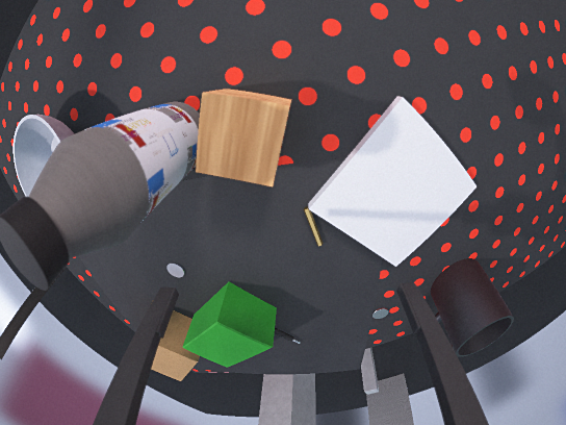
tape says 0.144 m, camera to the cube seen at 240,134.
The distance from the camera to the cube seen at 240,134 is 0.144 m.
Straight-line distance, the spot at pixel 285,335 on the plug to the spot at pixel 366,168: 0.281 m.
